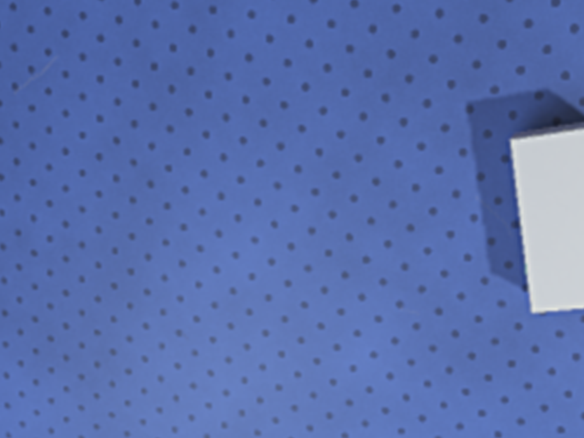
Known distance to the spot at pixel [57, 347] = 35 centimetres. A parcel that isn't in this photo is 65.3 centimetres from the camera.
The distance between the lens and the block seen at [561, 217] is 25.2 centimetres.
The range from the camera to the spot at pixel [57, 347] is 35 centimetres.
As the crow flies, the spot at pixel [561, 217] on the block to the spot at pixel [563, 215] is 0.1 centimetres.
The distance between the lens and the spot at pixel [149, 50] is 31 centimetres.
